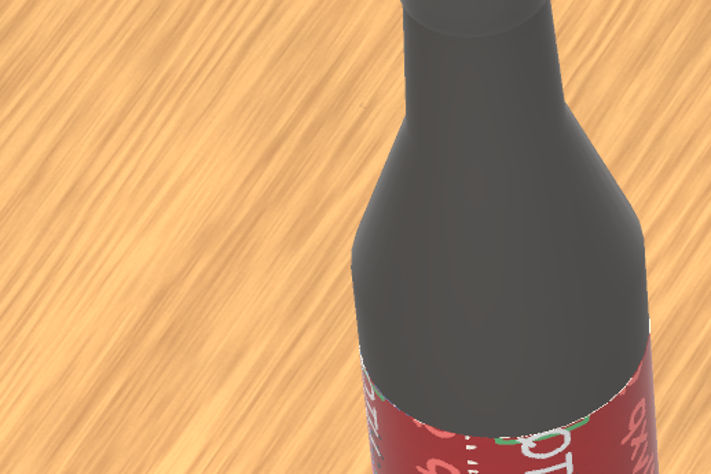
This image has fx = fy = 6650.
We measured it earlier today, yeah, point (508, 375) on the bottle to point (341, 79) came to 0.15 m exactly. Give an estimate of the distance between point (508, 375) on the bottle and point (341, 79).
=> 0.15 m
